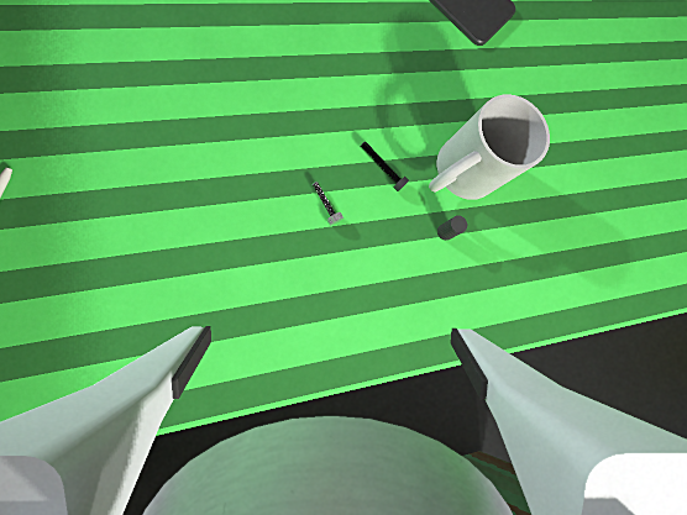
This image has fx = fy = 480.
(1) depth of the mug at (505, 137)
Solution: Roughly 17.7 inches.
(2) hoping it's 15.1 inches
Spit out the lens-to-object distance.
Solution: Estimated at 17.7 inches.
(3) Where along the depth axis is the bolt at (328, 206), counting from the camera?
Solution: It's roughly 16.7 inches from the lens.
